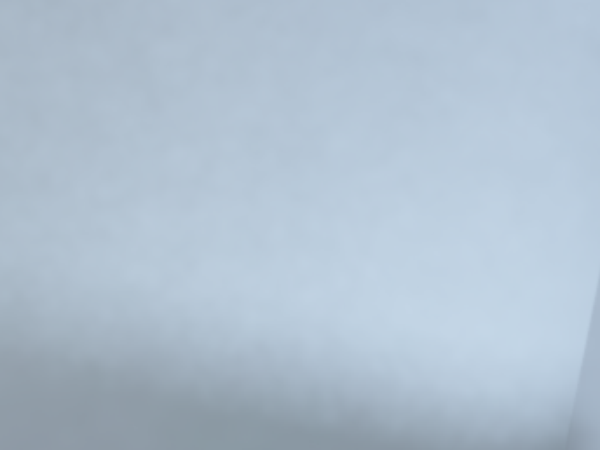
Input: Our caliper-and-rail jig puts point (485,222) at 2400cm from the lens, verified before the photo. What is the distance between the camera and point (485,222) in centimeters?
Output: Roughly 23.5cm. The 2400cm figure must have the wrong number or unit.
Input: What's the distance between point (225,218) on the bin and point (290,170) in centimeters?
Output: 2.9cm
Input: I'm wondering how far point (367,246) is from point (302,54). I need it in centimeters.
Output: 7.2cm
